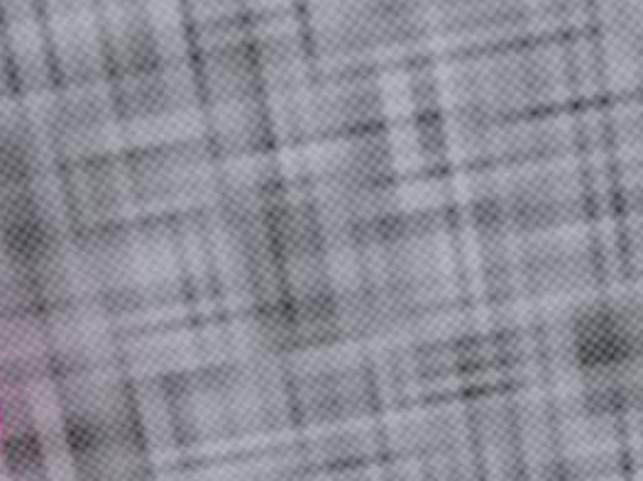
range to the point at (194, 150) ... 236 mm
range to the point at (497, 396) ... 244 mm
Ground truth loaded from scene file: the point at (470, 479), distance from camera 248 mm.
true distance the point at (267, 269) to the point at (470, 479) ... 63 mm
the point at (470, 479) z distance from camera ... 248 mm
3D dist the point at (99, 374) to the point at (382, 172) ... 73 mm
